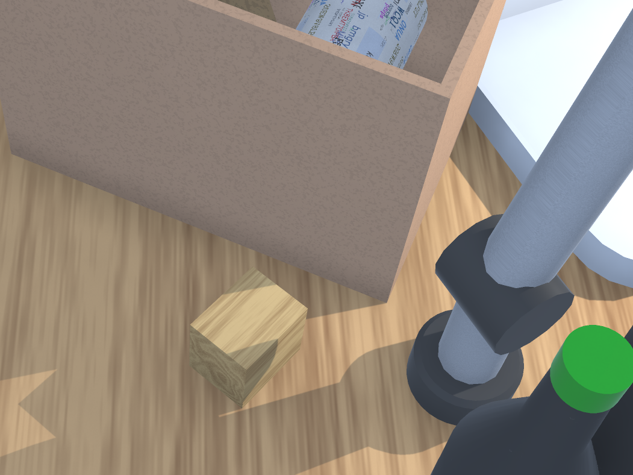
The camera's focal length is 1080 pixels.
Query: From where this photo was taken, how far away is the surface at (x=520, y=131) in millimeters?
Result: 875 mm
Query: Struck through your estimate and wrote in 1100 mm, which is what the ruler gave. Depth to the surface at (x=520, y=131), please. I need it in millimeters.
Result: 1100 mm
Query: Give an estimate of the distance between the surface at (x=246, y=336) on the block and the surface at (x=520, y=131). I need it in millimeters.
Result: 403 mm
